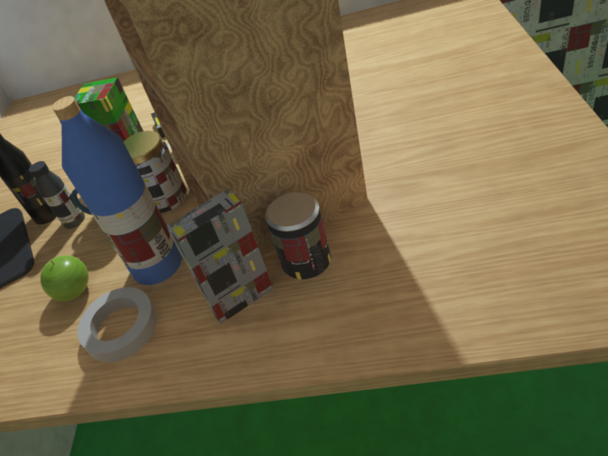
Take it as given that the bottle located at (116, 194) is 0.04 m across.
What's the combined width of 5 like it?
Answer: 0.2 m.
